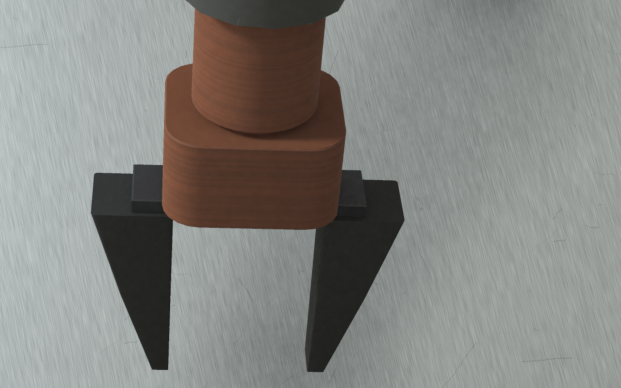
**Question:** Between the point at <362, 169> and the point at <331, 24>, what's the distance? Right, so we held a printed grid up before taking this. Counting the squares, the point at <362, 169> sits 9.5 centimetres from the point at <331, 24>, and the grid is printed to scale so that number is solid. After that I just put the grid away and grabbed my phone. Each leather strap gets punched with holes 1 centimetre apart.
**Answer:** Based on your figure, 9.5 centimetres.

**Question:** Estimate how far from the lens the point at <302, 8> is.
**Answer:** Depth: 50.2 centimetres.

